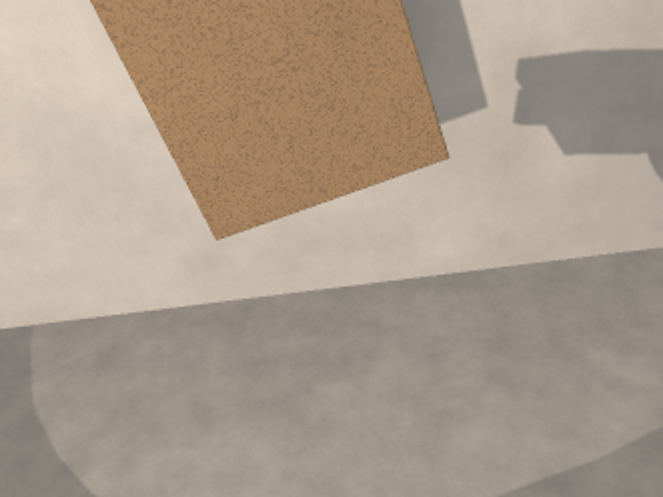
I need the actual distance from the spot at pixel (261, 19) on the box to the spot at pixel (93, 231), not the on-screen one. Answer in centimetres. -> Close to 20.9cm.
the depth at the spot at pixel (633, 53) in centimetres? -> Depth: 43.1cm.
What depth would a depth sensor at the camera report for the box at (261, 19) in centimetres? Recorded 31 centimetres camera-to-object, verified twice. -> Based on your figure, 31cm.
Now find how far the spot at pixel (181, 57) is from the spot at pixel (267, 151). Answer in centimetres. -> It comes to 5.5cm.
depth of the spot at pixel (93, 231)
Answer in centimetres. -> The depth is 46cm.
